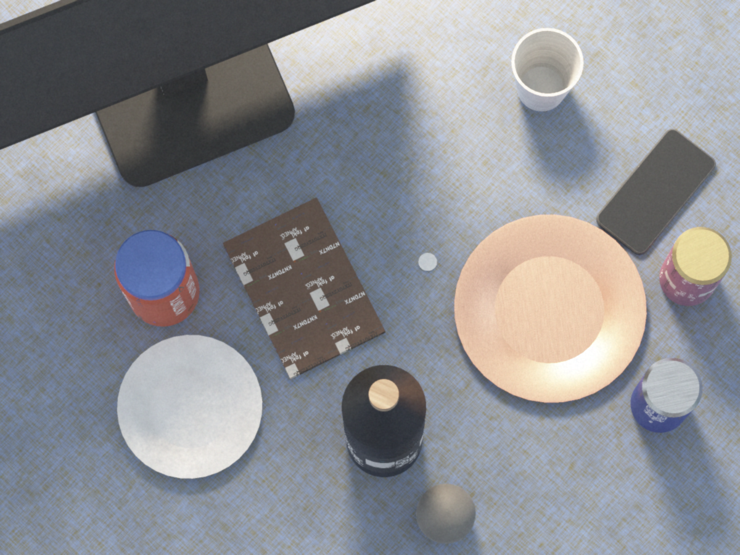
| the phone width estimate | 0.07 m |
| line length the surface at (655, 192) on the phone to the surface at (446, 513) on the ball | 0.46 m |
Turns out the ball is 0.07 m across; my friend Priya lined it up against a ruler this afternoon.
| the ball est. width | 0.07 m |
